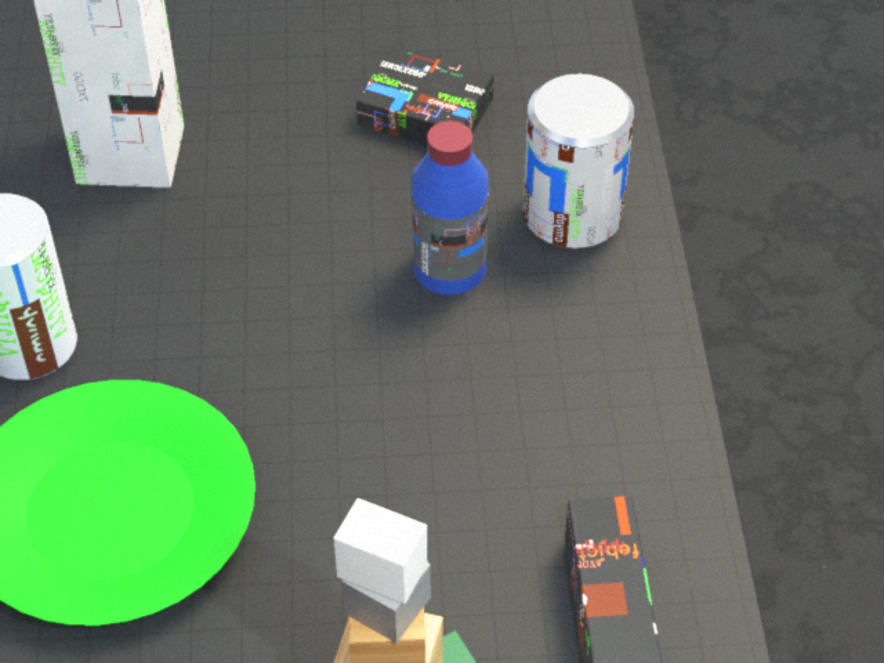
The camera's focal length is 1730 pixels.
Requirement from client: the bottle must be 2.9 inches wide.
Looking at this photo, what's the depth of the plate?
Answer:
44.2 inches
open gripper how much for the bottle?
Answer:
2 inches
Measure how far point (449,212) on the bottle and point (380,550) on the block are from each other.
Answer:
14 inches
